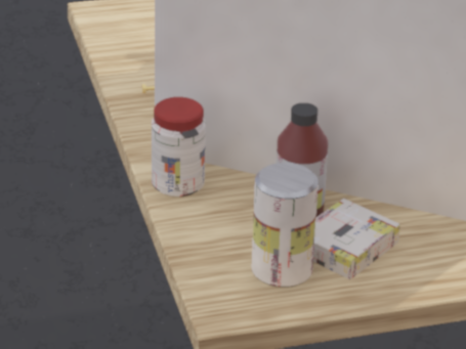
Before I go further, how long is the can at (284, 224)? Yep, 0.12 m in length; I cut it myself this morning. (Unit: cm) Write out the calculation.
Physical span ≈ 12.0 cm (from the question)
There's nothing to calculate: the length is 12.0 cm.
